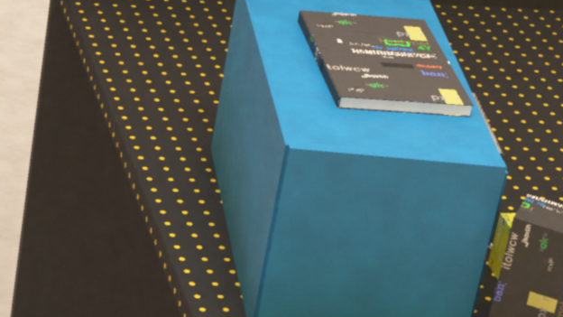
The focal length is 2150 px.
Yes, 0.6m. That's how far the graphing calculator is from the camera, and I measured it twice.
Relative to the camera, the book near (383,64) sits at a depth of 2.6m.
